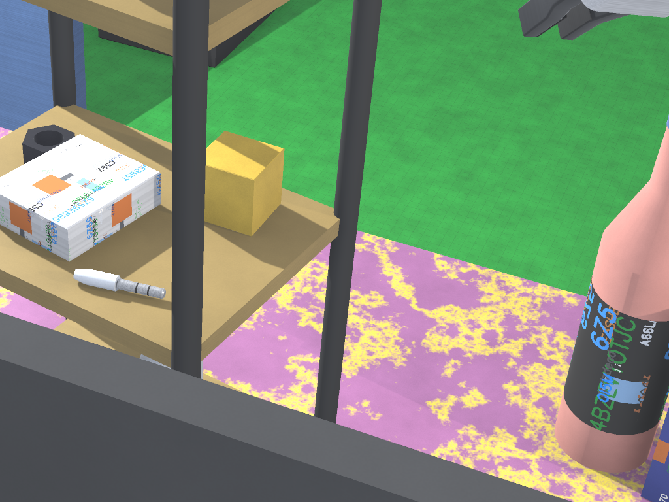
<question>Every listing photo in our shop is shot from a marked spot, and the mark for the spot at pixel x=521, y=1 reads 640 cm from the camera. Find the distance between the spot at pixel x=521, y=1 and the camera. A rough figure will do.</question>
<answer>Based on your figure, 640 cm.</answer>
